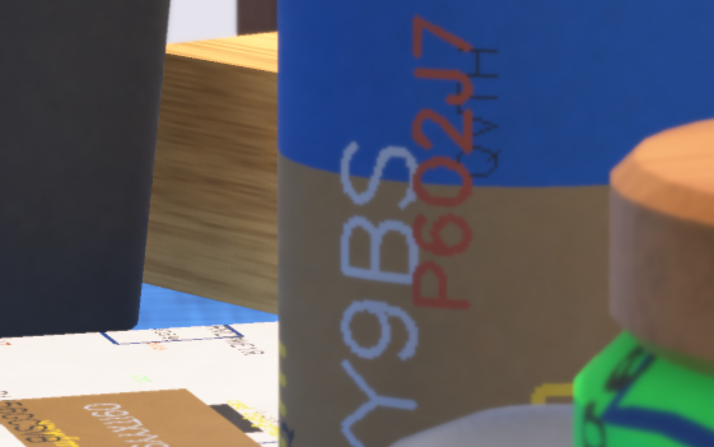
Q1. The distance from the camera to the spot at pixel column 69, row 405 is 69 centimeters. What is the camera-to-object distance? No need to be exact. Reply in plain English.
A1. Depth: 69 centimeters.

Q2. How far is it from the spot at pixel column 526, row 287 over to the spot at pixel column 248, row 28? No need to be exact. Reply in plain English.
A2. I get 197 centimeters.

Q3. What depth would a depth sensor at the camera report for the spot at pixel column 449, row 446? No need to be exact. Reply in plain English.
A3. The camera is 42 centimeters from the spot at pixel column 449, row 446.

